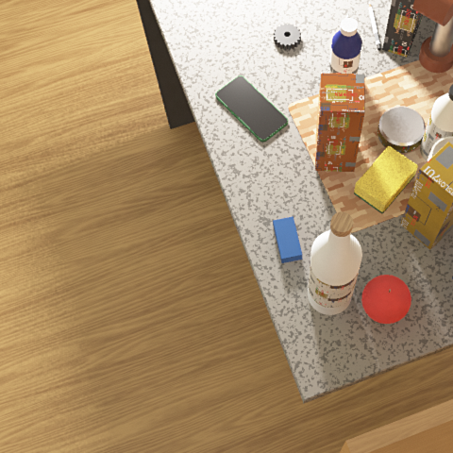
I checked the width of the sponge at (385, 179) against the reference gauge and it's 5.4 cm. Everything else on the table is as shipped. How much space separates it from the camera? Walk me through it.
Actual span ≈ 5.4 cm, as given
Opposite edges: (370, 166), (401, 192)
Span in the image = sqrt((401 - 370)^2 + (192 - 166)^2) = 40 px
Focal length ≈ 760 px
Depth = focal length * actual span / span in the image = 760 * 5.4 / 40 = 102.6 cm
